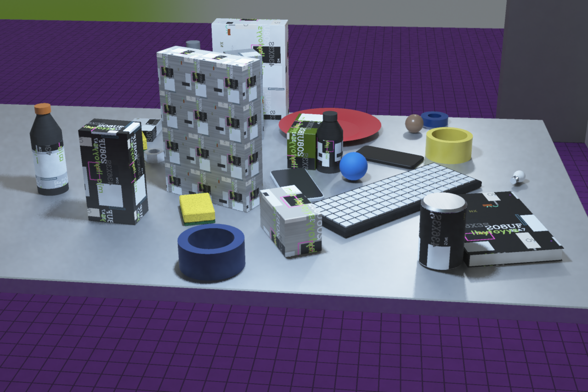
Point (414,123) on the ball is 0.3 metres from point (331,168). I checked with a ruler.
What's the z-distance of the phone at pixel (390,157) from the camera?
approx. 1.81 metres
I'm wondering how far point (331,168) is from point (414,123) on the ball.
0.3 metres
